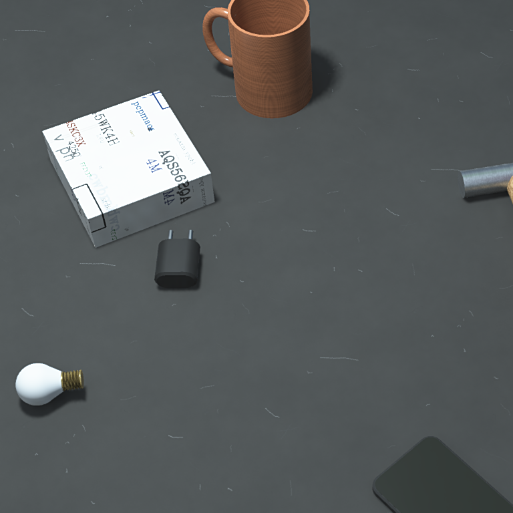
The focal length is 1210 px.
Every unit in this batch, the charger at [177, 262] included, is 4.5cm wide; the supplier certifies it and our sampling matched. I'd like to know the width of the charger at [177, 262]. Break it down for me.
Actual size = 4.5 cm (as stated)
No estimate is needed, so the answer is 4.5 cm.
